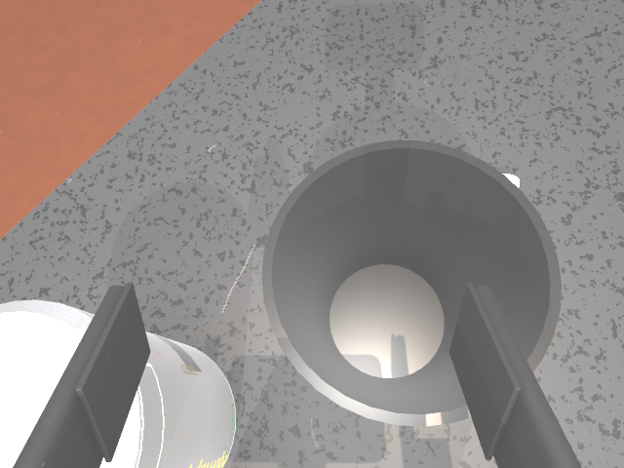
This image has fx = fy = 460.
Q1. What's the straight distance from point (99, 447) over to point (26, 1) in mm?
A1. About 2001 millimeters, straight-line.

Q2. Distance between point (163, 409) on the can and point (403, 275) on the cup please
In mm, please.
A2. Approximately 133 millimeters.

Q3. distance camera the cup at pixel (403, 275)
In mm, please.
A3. The cup at pixel (403, 275) sits about 228 millimeters away.

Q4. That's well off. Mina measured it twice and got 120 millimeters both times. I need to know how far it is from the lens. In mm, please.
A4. 120 millimeters.

